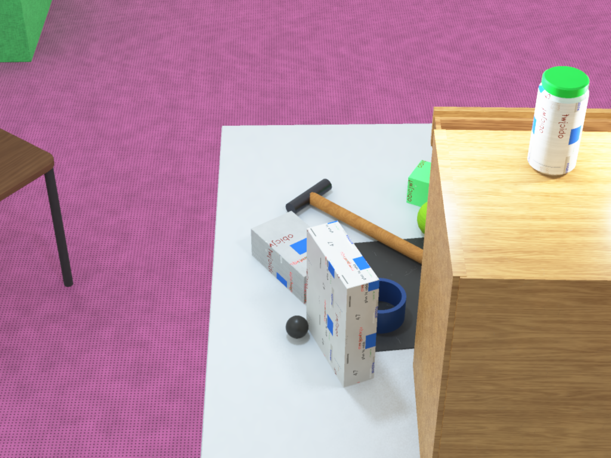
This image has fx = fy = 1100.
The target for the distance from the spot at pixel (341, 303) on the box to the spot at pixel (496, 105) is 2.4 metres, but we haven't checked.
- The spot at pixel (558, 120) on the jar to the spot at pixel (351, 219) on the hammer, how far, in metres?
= 0.76
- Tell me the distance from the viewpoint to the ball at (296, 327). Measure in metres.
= 1.88
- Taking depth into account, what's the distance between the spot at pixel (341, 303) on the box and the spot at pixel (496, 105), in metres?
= 2.55
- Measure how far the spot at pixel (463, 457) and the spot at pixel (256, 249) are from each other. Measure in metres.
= 0.68
